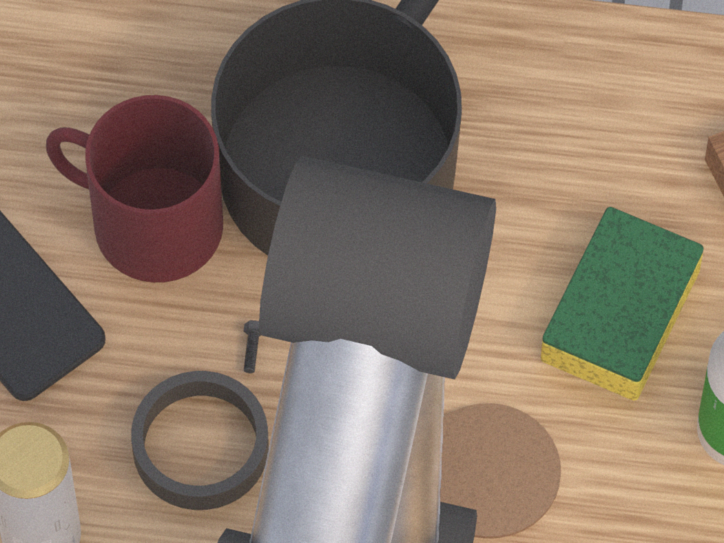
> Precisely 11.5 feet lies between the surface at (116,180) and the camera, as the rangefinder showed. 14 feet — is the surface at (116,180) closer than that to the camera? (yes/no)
Yes.
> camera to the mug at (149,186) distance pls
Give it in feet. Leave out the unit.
11.5
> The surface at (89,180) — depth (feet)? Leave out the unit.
11.1
